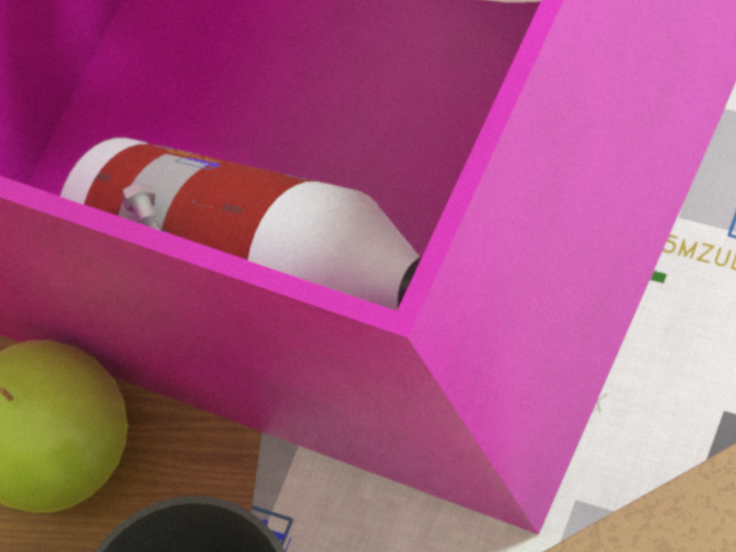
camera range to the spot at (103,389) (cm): 108
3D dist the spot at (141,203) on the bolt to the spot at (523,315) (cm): 18
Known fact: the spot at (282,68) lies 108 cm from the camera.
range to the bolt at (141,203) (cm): 97
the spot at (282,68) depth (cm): 108
